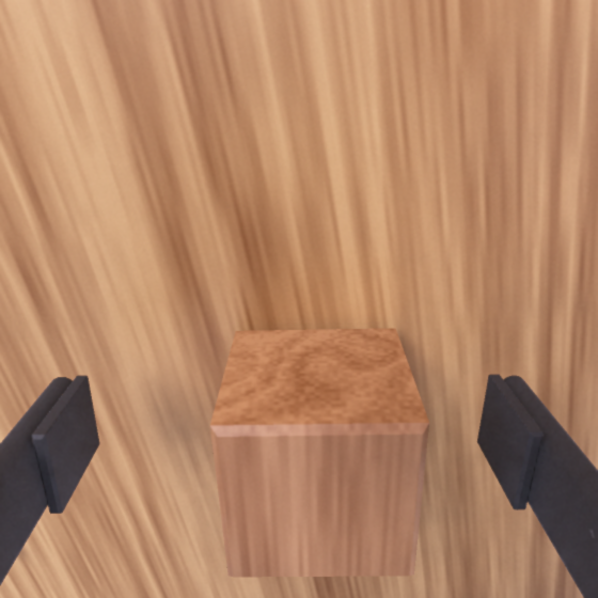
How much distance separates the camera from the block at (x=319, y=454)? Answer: The block at (x=319, y=454) has a depth from the camera of 0.082 m.
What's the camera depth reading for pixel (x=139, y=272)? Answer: The depth of pixel (x=139, y=272) is 0.108 m.
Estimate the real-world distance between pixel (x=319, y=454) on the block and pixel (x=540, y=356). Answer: The direct distance between pixel (x=319, y=454) on the block and pixel (x=540, y=356) works out to 0.063 m.
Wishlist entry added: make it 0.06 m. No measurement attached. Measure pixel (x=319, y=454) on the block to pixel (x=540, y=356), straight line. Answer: Measured in 3D, the distance from pixel (x=319, y=454) on the block to pixel (x=540, y=356) is 0.063 m.
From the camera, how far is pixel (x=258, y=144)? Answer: The z-distance from the camera to pixel (x=258, y=144) is 0.097 m.
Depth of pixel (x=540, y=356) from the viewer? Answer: The camera is separated from pixel (x=540, y=356) by 0.115 m.
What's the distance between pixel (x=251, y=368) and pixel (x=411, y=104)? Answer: The distance from pixel (x=251, y=368) to pixel (x=411, y=104) is 0.059 m.
